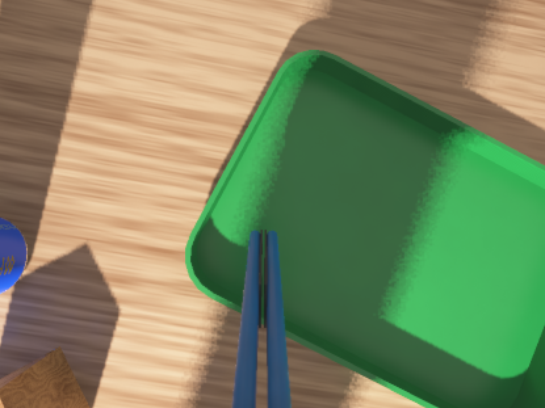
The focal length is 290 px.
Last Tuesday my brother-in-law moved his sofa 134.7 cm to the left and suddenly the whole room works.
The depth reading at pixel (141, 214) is 20 cm.
